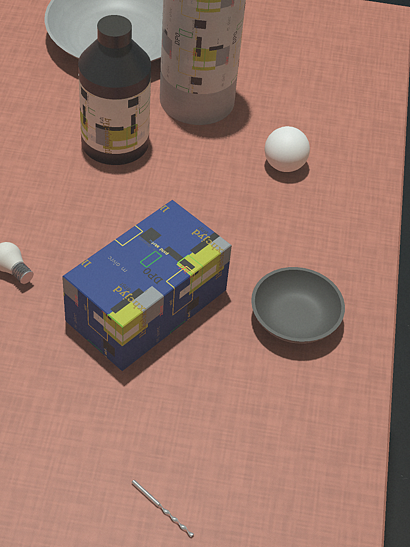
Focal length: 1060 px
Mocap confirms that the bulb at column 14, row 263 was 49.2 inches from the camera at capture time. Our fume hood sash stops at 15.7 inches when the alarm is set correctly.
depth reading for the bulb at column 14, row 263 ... 49.2 inches
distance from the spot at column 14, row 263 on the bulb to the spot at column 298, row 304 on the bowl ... 13.4 inches
